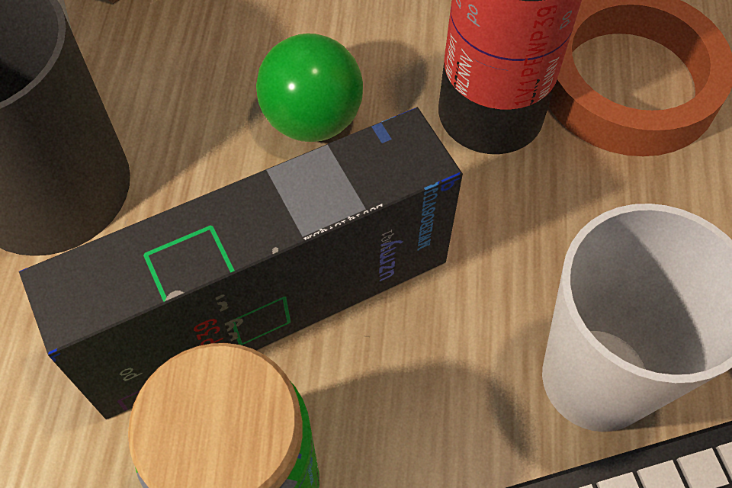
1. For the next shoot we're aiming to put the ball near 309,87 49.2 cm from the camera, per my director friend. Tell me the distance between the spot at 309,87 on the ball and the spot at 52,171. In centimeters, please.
12.9
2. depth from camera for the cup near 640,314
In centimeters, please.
38.6
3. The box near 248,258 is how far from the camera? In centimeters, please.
33.7
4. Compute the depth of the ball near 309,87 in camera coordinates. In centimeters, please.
42.1
